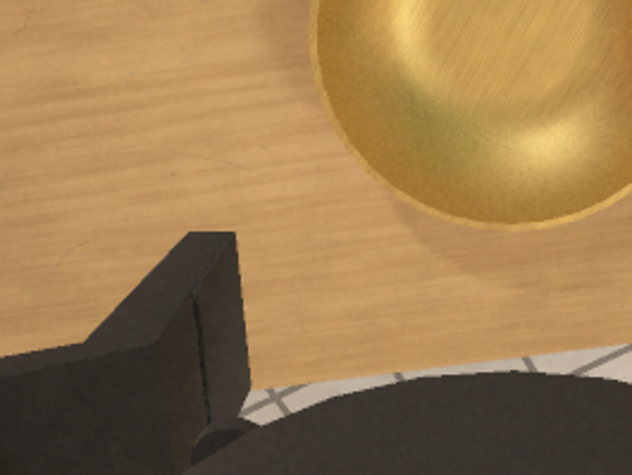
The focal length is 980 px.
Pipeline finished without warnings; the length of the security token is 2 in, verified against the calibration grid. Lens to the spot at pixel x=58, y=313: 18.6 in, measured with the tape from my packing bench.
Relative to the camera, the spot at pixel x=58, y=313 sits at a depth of 18.6 in.
